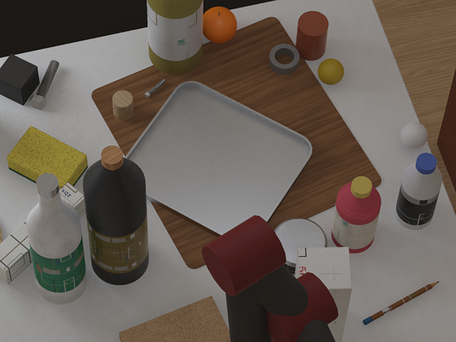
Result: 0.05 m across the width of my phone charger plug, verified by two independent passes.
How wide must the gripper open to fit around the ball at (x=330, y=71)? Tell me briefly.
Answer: It measures about 0.04 m.
